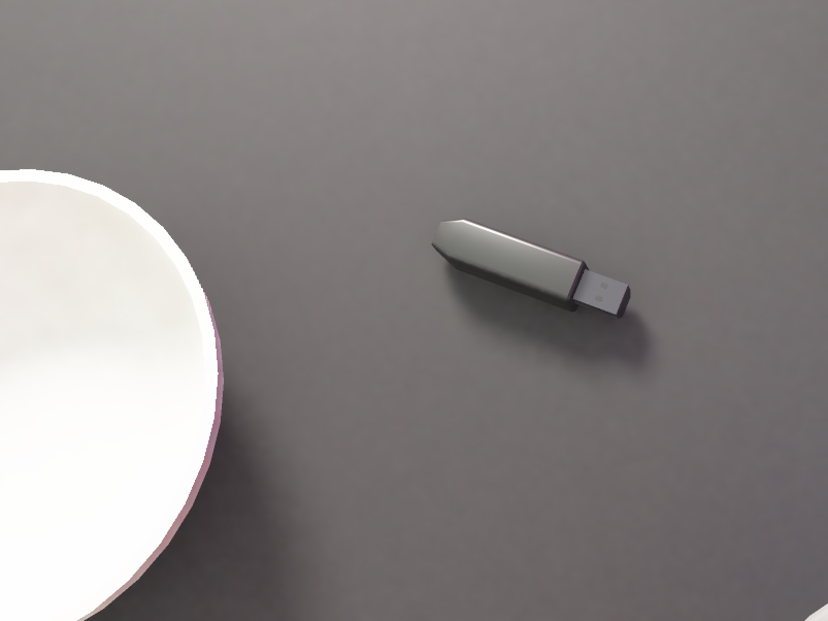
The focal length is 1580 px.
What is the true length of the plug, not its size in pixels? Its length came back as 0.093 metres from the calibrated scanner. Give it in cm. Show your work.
Physical size ≈ 9.3 cm, as given
There's nothing to calculate: the length is 9.3 cm.
